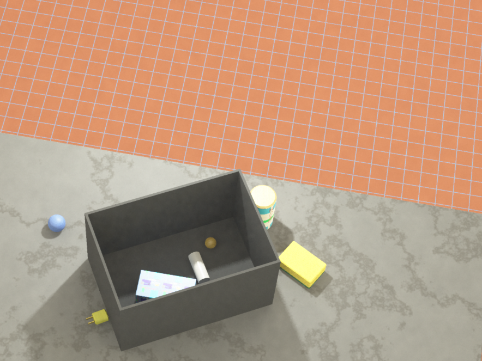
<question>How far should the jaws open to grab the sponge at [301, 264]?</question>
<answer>7 cm.</answer>
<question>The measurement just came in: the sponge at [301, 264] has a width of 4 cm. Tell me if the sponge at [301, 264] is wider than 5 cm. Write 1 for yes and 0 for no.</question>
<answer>0</answer>
